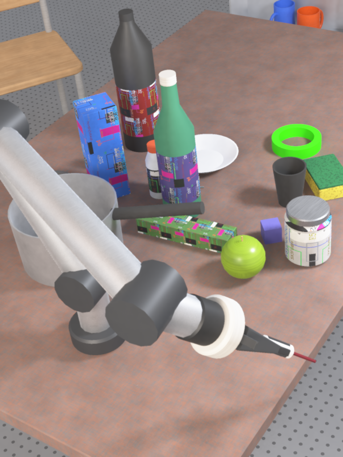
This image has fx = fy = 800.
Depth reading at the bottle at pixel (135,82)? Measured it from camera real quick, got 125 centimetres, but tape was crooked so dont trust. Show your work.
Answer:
Physical size ≈ 8.6 cm
Opposite edges: (115, 83), (155, 77)
Size in pixels = √((155 - 115)² + (83 - 77)²) = 40 px
Depth = focal length × physical size / size in pixels = 800 × 8.6 / 40 = 172.0 cm
